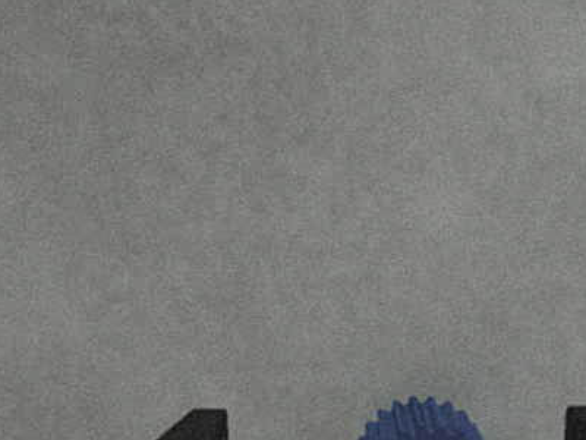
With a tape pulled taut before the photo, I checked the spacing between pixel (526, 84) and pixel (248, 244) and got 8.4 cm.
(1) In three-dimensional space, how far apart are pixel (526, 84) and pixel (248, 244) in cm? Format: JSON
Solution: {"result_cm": 8.4}
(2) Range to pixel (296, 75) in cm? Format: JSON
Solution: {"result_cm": 13.6}
